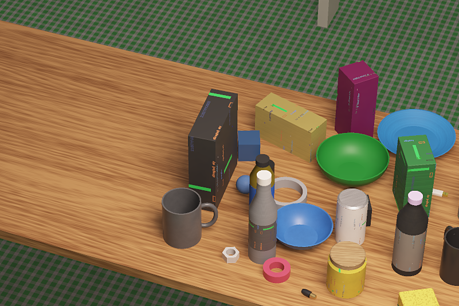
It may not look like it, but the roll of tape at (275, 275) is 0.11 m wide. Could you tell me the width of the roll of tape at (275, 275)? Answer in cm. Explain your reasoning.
Physical size = 11.0 cm (your figure)
No estimate is needed, so the answer is 11.0 cm.
